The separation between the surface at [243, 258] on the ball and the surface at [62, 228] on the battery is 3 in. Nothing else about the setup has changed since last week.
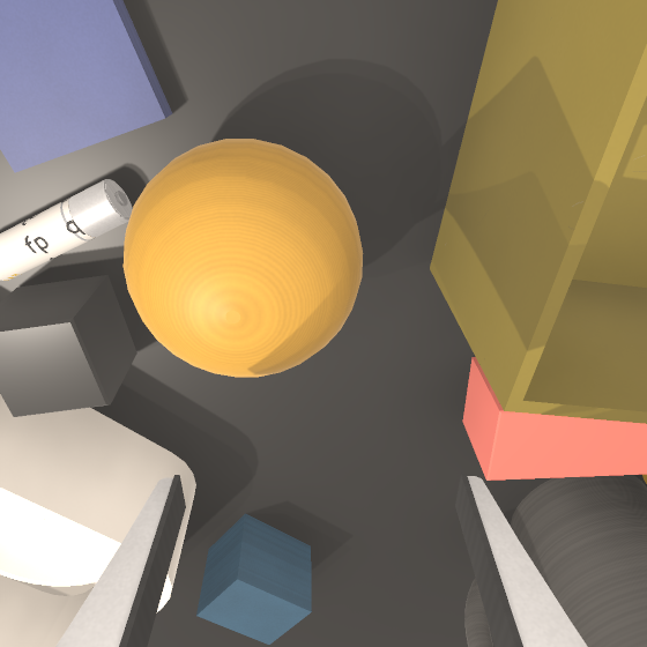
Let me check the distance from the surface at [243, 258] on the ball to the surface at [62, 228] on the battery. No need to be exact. It comes to 3 in.
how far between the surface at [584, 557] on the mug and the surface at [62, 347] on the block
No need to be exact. It comes to 8 in.
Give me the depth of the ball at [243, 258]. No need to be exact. That's 4 in.
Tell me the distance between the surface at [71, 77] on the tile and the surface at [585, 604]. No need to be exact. Straight line: 10 in.
